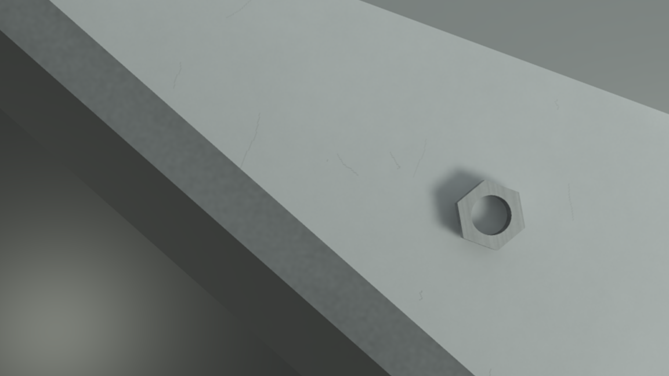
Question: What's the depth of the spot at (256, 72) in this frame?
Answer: It's about 295 millimeters away.

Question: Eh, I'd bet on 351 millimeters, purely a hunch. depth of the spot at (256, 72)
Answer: The spot at (256, 72) sits about 295 millimeters away.

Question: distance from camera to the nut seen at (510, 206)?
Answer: 284 millimeters from the camera.

